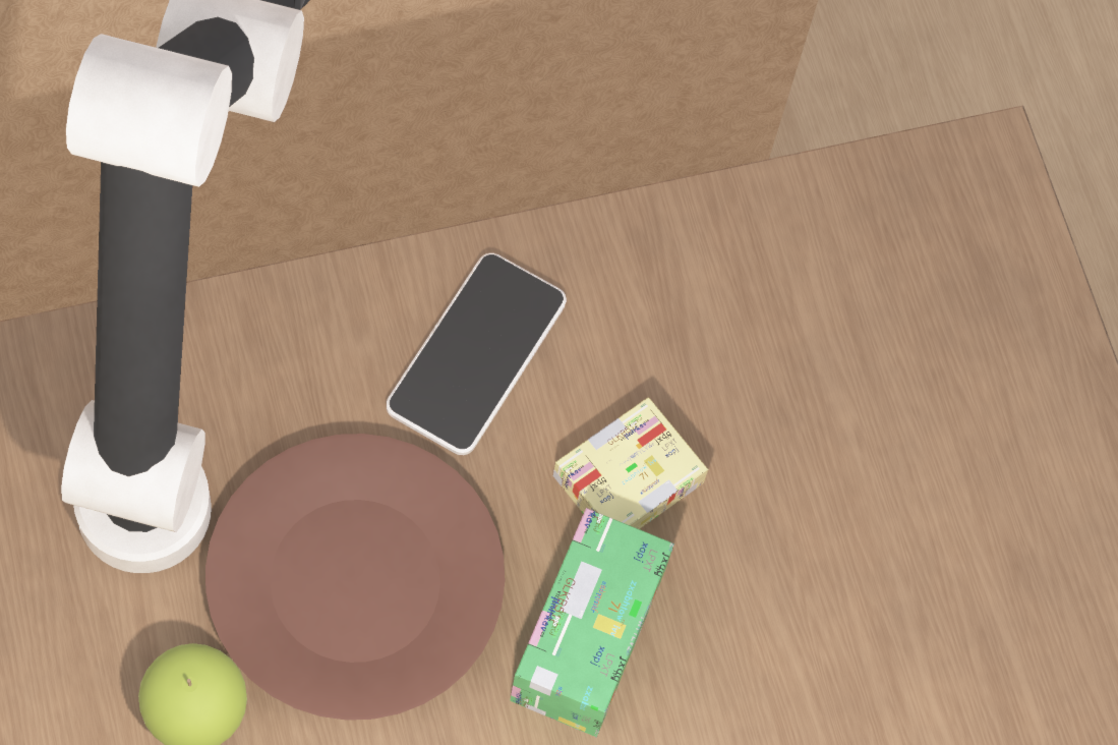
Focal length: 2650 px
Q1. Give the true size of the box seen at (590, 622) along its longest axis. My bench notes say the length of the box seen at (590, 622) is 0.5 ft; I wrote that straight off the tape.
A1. 0.5 ft.

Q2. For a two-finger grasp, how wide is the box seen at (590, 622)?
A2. Around 0.2 ft.

